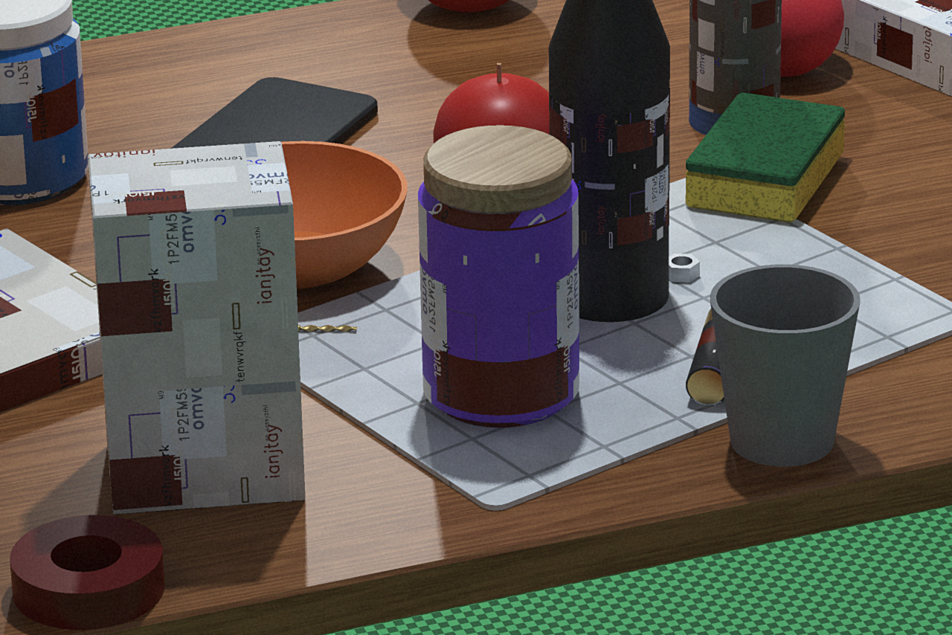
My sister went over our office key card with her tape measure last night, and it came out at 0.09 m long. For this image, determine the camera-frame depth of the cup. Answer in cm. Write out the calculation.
Physical span ≈ 9.7 cm
Edge pixels: (785, 265), (785, 466)
Apparent span = 466 - 265 = 201 px
Focal length ≈ 4110 px
Depth = focal length * physical span / apparent span = 4110 * 9.7 / 201 = 198.3 cm
